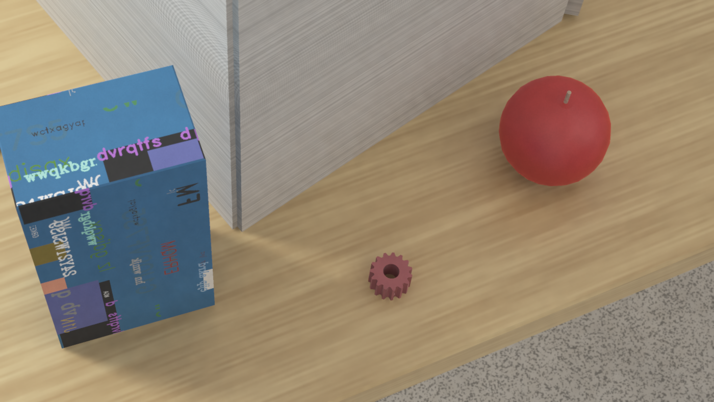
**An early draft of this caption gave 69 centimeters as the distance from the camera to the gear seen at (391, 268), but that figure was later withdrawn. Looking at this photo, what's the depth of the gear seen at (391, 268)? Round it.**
75 centimeters

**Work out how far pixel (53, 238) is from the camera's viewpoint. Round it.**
62 centimeters

